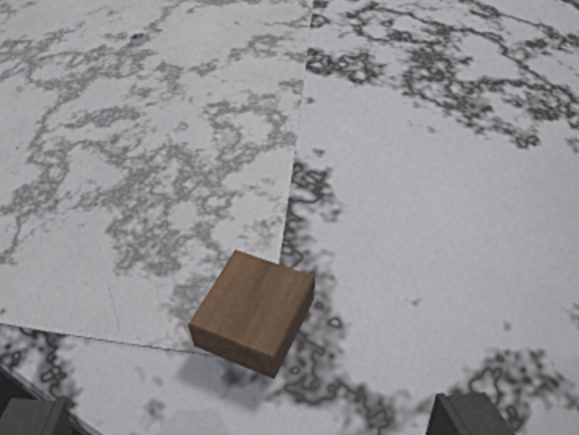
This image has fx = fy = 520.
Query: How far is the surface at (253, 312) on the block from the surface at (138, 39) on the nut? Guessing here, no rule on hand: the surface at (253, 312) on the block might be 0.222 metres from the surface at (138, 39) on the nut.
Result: 0.23 metres
